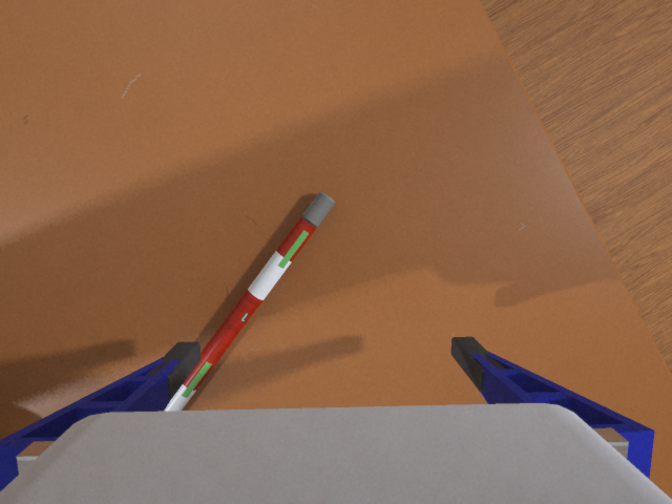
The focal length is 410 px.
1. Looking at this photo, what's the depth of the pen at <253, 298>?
17.9 cm
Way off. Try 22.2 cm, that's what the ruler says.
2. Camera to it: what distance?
22.2 cm
